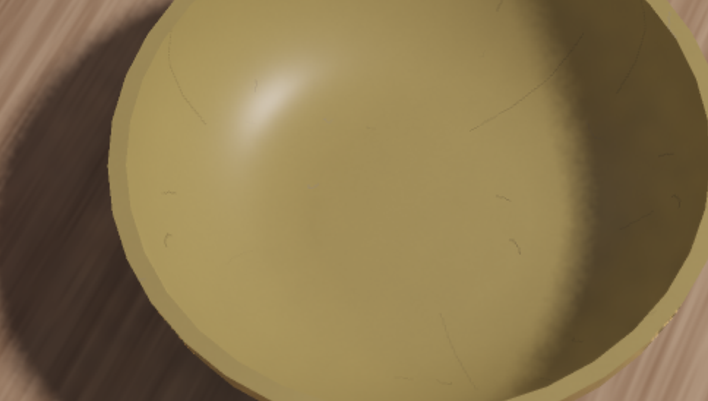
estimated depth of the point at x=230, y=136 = 34.2 cm
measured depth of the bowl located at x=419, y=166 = 34.2 cm
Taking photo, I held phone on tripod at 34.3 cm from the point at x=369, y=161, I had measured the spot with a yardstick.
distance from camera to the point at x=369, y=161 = 34.3 cm
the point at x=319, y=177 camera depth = 34.2 cm
